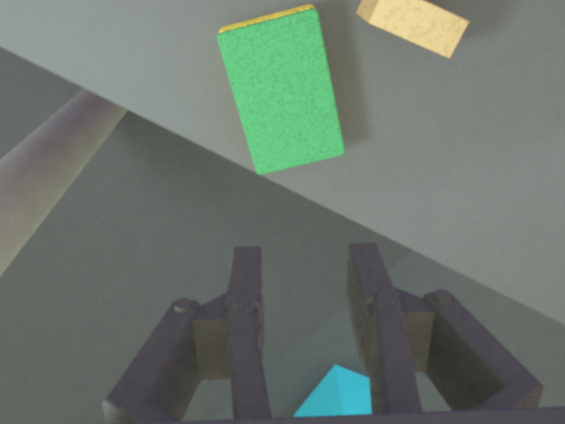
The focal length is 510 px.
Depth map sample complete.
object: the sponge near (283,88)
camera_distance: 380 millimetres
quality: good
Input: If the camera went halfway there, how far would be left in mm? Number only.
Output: 190
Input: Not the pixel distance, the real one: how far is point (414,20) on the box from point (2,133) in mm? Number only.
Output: 1047
